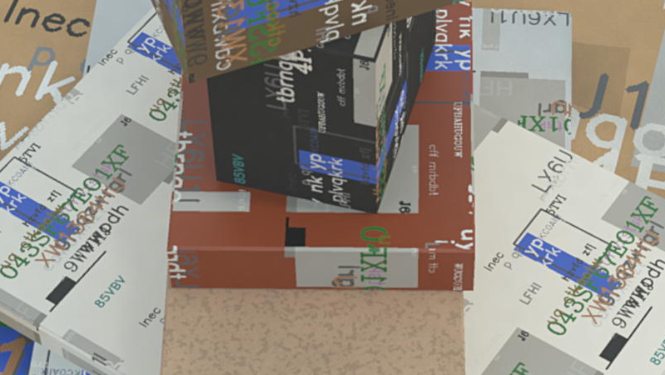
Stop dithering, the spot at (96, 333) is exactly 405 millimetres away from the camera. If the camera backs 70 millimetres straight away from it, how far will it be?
475 millimetres
